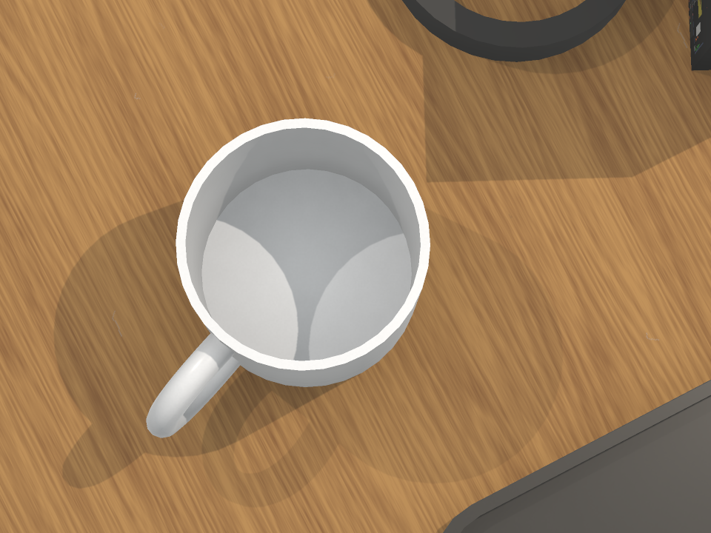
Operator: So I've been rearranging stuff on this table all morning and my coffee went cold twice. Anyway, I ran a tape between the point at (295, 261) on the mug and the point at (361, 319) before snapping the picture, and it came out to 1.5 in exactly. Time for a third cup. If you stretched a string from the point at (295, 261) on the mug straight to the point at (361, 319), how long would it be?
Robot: 1.5 in
